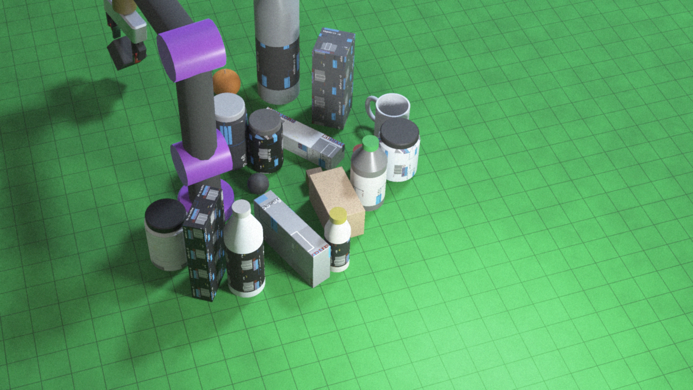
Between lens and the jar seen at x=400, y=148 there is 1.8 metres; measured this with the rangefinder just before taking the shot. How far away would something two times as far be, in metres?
Going by the figure you gave, it's 3.6 metres.
